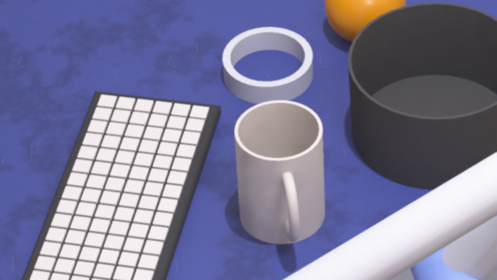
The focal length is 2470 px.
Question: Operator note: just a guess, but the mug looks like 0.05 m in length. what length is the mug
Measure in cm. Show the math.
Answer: Distance from the camera ≈ 232.7 cm
Edges: (277, 100), (282, 243)
Apparent size = sqrt((282 - 277)^2 + (243 - 100)^2) = 143 px
True size = distance from the camera * apparent size / focal length = 232.7 * 143 / 2470 = 13.5 cm
